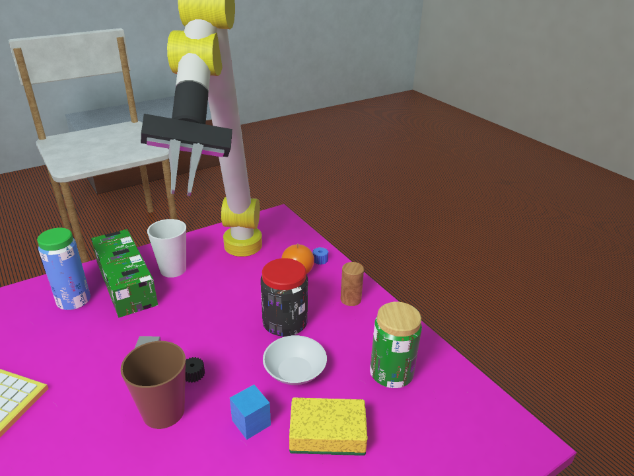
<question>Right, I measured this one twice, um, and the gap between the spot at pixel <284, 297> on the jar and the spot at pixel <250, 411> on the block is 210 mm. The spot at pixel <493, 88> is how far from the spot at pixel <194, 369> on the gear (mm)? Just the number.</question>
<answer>3314</answer>
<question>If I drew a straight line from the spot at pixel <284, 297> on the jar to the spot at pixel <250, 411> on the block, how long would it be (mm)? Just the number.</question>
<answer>210</answer>
